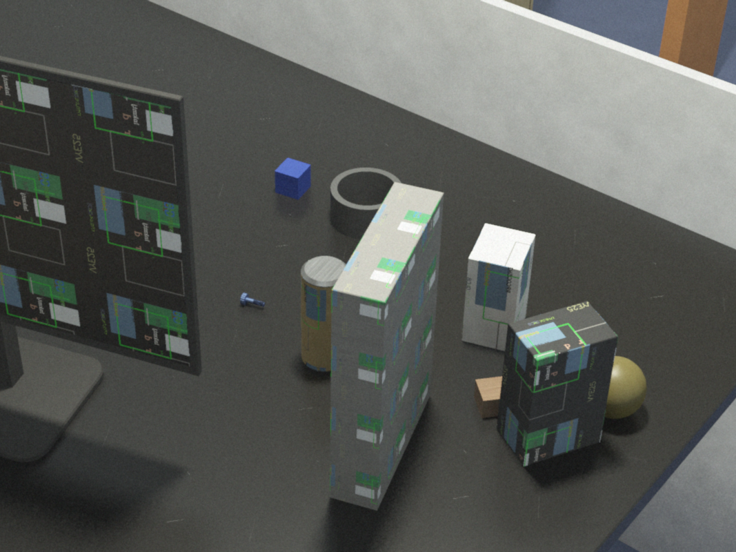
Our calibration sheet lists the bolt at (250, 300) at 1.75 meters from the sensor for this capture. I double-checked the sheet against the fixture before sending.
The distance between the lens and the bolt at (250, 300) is 1.75 meters.
